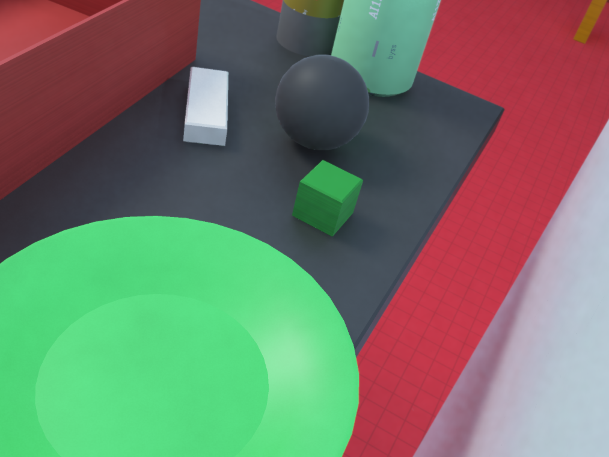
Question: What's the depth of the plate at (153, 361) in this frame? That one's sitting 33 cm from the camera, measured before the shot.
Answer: 33 cm.

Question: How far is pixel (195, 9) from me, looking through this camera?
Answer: 53.1 cm.

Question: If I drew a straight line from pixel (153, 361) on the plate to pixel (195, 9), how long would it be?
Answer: 31.9 cm.

